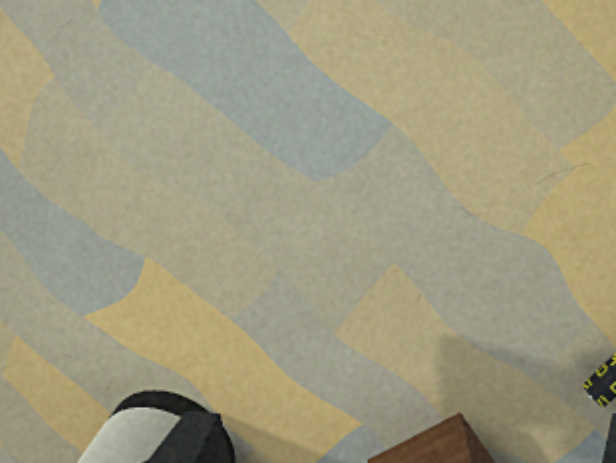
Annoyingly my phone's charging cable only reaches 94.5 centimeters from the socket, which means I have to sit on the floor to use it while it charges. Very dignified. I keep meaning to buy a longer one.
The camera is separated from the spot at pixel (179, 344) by 23.7 centimeters.
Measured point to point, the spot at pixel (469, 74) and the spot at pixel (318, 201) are 7.3 centimeters apart.
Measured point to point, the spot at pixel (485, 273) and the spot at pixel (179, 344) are 13.1 centimeters apart.
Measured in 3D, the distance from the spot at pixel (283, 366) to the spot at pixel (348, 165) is 8.8 centimeters.
